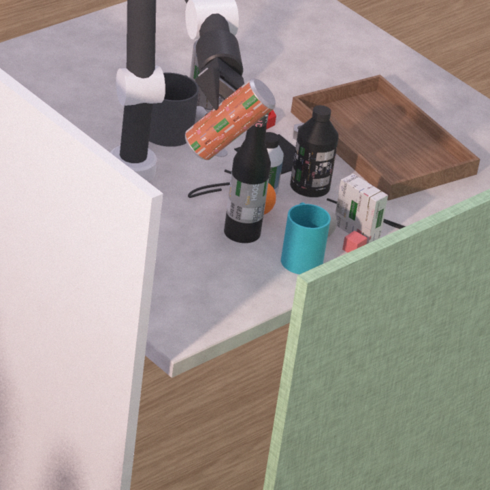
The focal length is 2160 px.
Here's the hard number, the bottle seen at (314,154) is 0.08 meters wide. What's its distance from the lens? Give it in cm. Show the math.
Physical size ≈ 8.0 cm (given)
Edges: (296, 148), (335, 154)
Size in the image = √((335 − 296)² + (154 − 148)²) = 39 px
Depth = focal length × physical size / size in the image = 2160 × 8.0 / 39 = 443.1 cm
